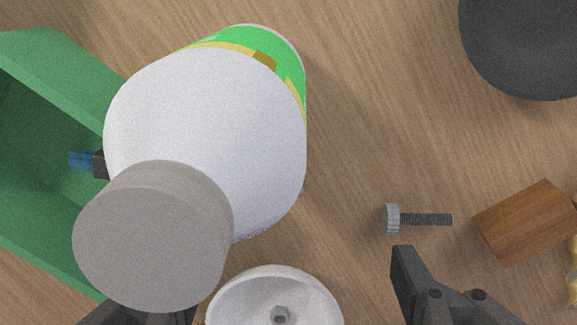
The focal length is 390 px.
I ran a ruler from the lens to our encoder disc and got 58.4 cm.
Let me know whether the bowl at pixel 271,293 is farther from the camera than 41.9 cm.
no
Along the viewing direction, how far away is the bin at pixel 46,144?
The camera depth at the bin at pixel 46,144 is 24 cm.
